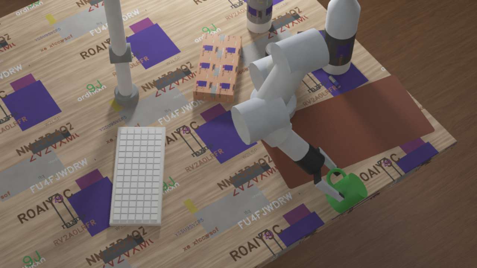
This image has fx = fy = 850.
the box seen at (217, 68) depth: 2.43 m.
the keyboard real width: 0.13 m.
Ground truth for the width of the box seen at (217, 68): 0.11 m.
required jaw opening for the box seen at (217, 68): 0.11 m.
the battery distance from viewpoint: 2.36 m.
